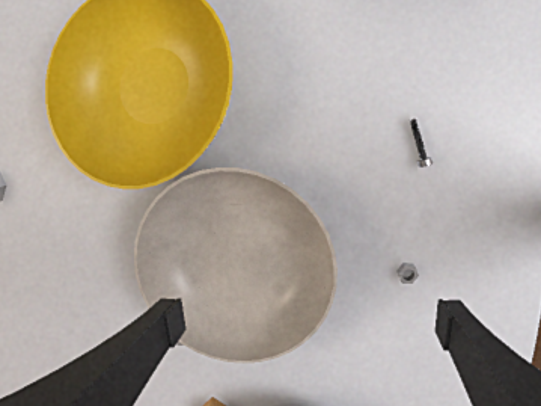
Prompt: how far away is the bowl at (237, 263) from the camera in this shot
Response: 0.402 metres.

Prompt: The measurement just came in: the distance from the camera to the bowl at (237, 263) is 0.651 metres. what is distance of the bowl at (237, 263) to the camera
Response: 0.651 metres.

